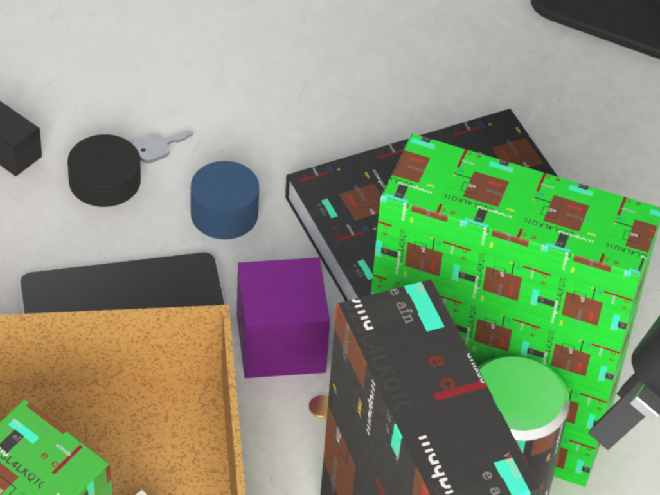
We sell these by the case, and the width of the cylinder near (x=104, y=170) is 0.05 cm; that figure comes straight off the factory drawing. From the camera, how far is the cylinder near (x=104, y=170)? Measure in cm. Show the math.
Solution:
0.05 cm can't be right, so I'll go by the picture.
Real span ~ 5.4 cm
Endpoints: (68, 170), (140, 170)
Span in pixels = 140 - 68 = 72 px
Focal length ~ 2050 px
Distance = focal length * real span / span in pixels = 2050 * 5.4 / 72 = 153.8 cm
